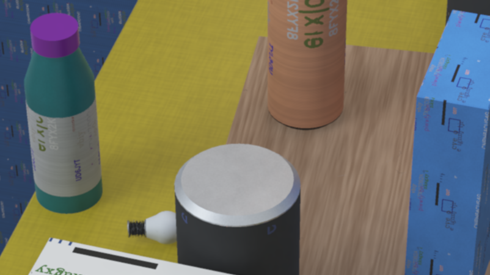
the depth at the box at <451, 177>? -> About 1115 mm.
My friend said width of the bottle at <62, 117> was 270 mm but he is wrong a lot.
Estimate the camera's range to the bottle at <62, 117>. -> About 1226 mm.
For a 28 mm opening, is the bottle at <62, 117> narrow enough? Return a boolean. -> False
